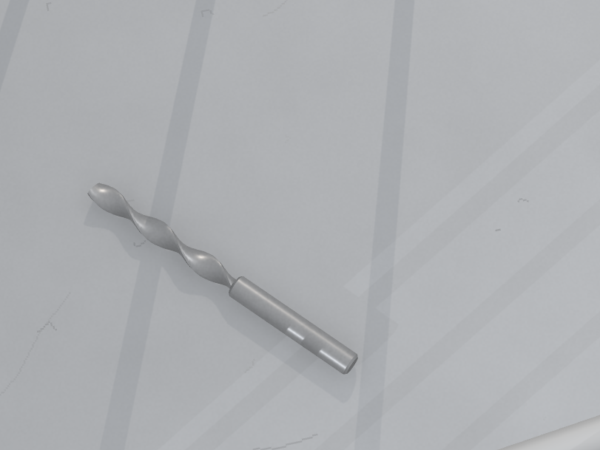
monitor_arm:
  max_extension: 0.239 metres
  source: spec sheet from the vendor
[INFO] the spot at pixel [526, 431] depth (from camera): 0.587 metres
